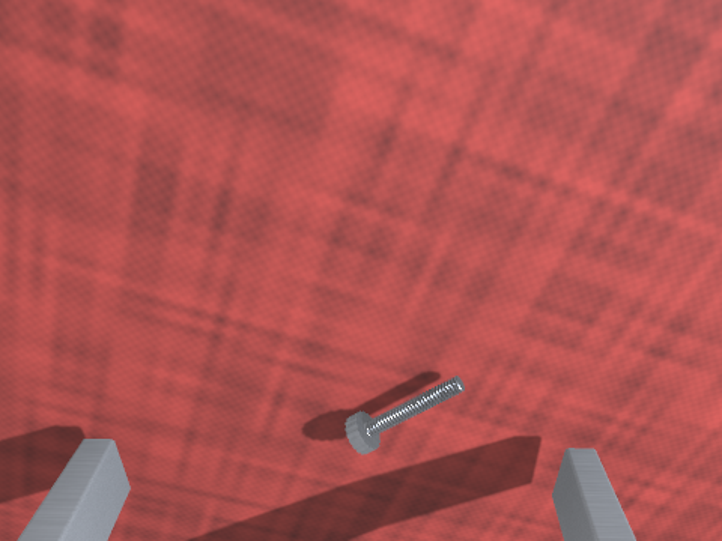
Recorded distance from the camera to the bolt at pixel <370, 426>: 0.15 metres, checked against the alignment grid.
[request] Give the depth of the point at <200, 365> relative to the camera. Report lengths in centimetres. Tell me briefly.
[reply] Along the camera's viewing axis, the point at <200, 365> is 15 cm out.
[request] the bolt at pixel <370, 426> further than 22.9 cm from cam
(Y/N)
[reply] N
